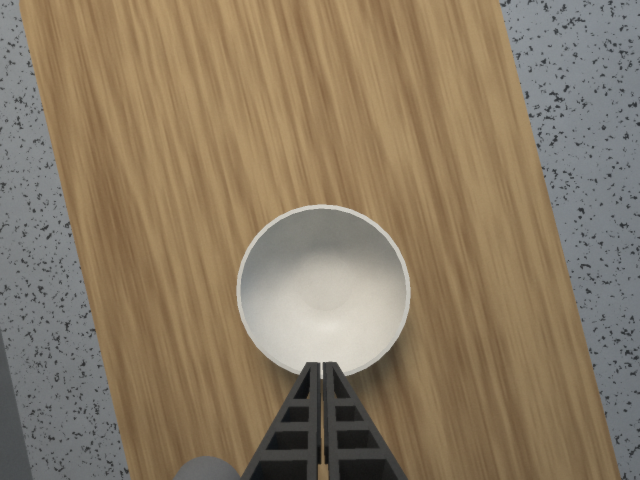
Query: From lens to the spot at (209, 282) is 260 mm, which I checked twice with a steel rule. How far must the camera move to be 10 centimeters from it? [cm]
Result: 16 centimeters
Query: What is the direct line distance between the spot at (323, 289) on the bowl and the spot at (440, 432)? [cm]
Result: 16 centimeters
